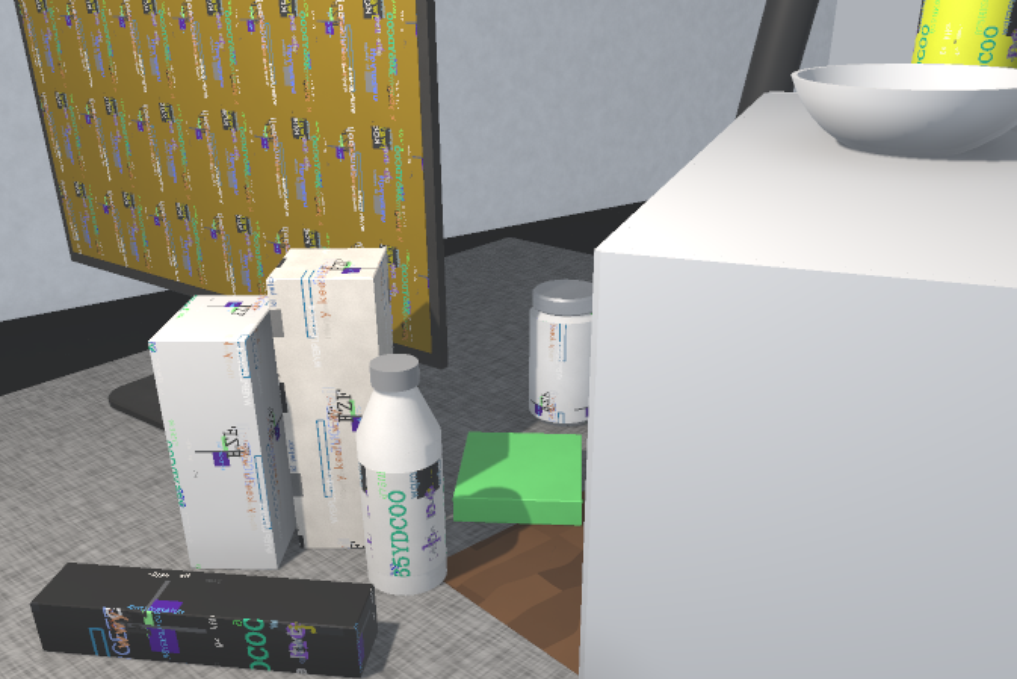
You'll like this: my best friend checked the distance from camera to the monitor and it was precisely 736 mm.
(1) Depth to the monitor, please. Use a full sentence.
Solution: The distance between the lens and the monitor is 736 mm.
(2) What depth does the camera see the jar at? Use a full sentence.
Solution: Seen from the camera, the jar lies at a depth of 780 mm.
